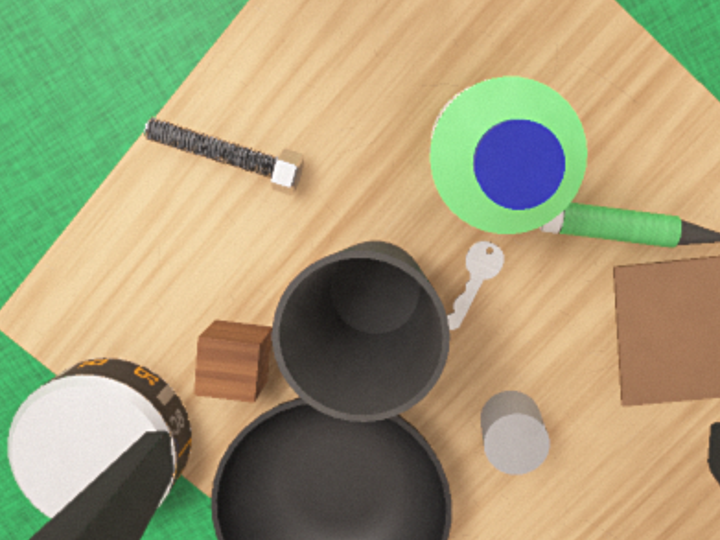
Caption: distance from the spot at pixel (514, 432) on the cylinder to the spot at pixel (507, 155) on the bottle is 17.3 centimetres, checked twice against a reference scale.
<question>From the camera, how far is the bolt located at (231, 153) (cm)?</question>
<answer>approximately 37.3 centimetres</answer>
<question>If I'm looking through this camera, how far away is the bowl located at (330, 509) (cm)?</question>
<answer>approximately 42 centimetres</answer>
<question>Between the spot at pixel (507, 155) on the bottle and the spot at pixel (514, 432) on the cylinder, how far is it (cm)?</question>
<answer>17.3 centimetres</answer>
